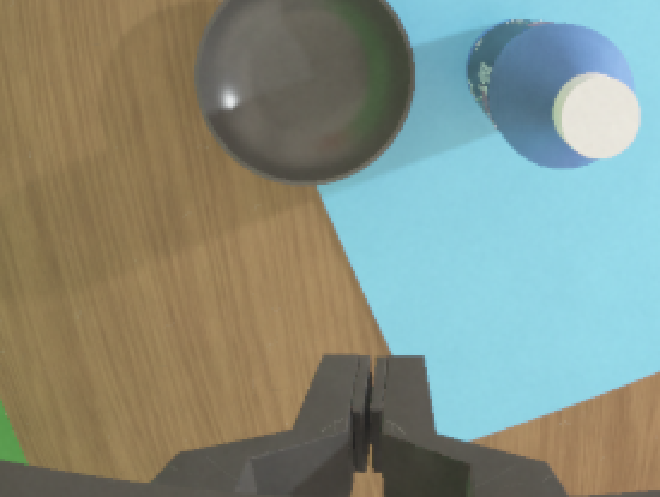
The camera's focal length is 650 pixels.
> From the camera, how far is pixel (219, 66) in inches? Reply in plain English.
In camera coordinates, pixel (219, 66) has a depth of 14.9 in.
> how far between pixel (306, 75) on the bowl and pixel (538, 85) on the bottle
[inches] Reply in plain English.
Taking depth into account, pixel (306, 75) on the bowl and pixel (538, 85) on the bottle are 7.1 in apart.
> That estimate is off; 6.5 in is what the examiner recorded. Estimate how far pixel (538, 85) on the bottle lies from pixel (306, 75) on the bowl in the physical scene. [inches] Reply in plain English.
The Euclidean distance from pixel (306, 75) on the bowl to pixel (538, 85) on the bottle measures 6.5 in.
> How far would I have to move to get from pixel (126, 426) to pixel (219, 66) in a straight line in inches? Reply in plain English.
Pixel (126, 426) and pixel (219, 66) are 10.8 in apart.
